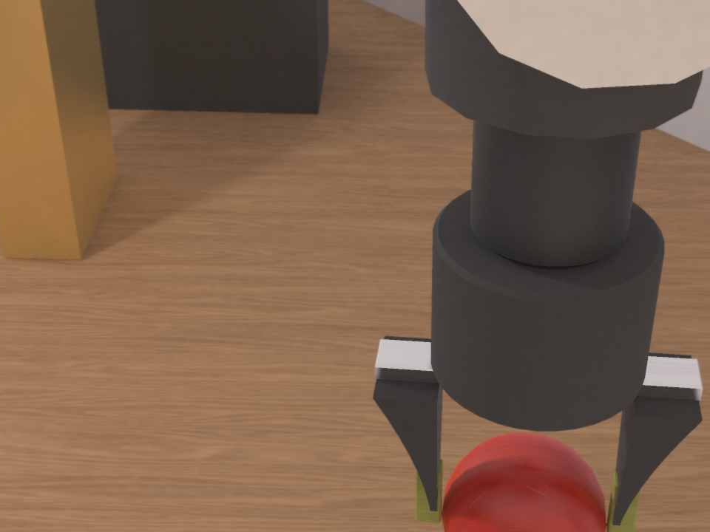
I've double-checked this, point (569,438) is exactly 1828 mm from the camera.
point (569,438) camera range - 1828 mm
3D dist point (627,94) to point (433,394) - 116 mm
